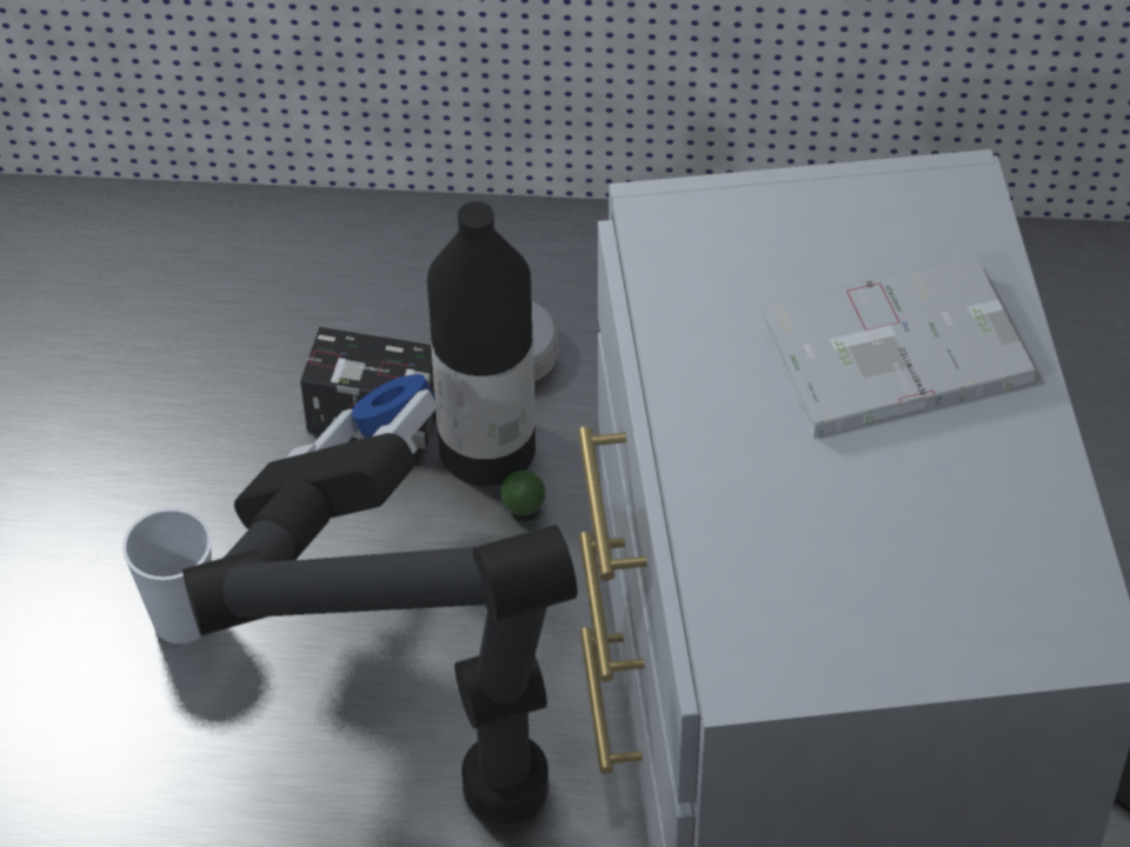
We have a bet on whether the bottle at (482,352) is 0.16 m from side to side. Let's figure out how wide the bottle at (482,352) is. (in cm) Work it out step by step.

Depth ≈ 234.8 cm
Endpoints: (431, 345), (532, 342)
Apparent size = sqrt((532 - 431)^2 + (345 - 342)^2) = 101 px
Focal length ≈ 2750 px
Real size = depth * apparent size / focal length = 234.8 * 101 / 2750 = 8.6 cm
